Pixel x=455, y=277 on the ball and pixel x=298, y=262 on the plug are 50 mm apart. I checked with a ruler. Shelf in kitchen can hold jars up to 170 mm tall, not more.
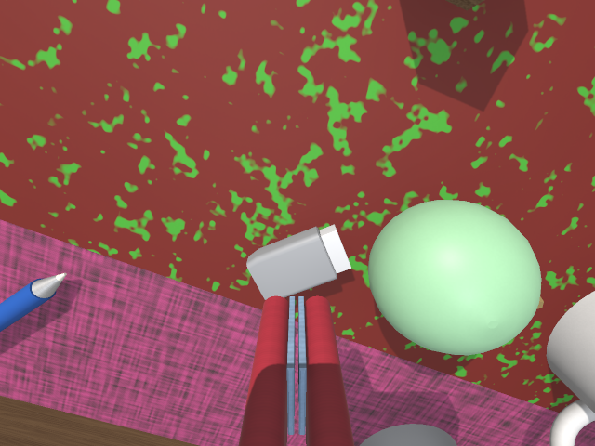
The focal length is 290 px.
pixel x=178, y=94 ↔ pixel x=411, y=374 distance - 152 mm
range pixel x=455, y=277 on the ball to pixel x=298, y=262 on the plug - 50 mm
